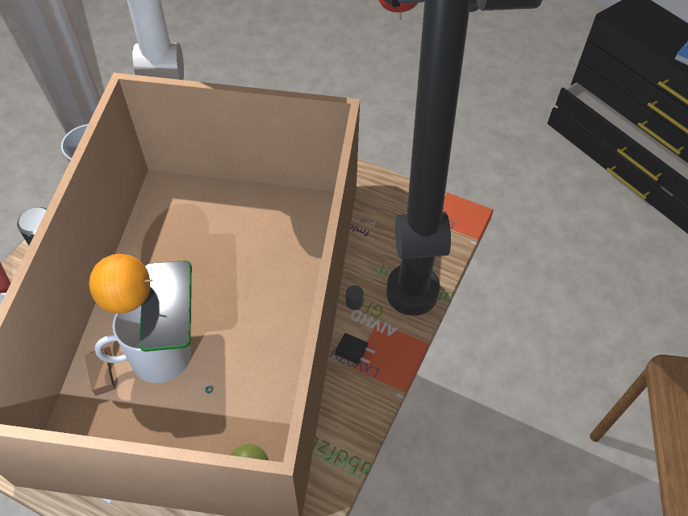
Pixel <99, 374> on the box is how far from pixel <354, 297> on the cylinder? Approximately 15.8 in
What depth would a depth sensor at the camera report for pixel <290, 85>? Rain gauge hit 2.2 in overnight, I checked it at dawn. Approximately 107.5 in
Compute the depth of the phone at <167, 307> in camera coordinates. Approximately 39.3 in
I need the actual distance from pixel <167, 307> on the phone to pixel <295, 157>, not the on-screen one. Approximately 14.5 in
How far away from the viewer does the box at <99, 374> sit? Approximately 41 in
